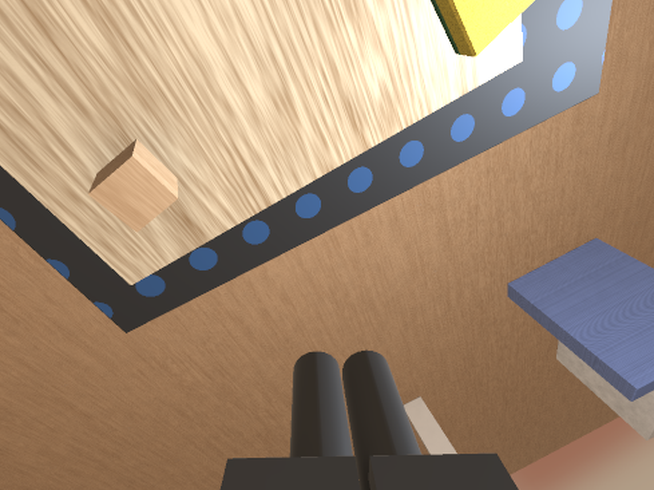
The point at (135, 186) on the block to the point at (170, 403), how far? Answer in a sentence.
Measured in 3D, the distance from the point at (135, 186) on the block to the point at (170, 403) is 1608 millimetres.
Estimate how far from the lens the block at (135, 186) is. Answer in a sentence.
In camera coordinates, the block at (135, 186) has a depth of 251 millimetres.
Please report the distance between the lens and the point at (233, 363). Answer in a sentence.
The camera is separated from the point at (233, 363) by 1564 millimetres.
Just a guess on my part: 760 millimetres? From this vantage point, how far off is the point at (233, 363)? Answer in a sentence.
Along the camera's viewing axis, the point at (233, 363) is 1564 millimetres out.
